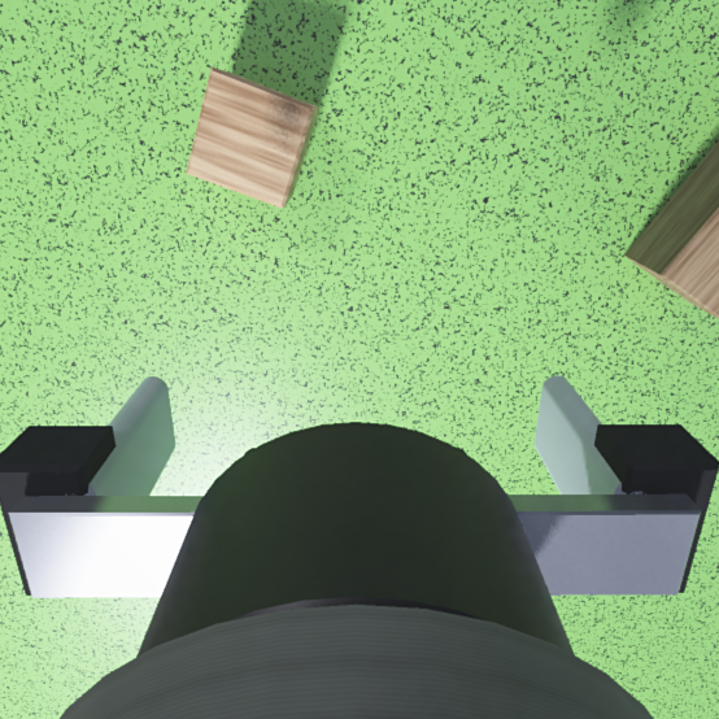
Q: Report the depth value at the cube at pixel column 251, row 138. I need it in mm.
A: The distance from the camera to the cube at pixel column 251, row 138 is 213 millimeters.
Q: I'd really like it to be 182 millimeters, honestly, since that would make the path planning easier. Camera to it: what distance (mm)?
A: The range from the camera to the cube at pixel column 251, row 138 is 213 millimeters.
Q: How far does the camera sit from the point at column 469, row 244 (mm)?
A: The camera sees the point at column 469, row 244 at a depth of 267 millimeters.
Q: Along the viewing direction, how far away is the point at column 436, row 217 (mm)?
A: Along the camera's viewing axis, the point at column 436, row 217 is 262 millimeters out.
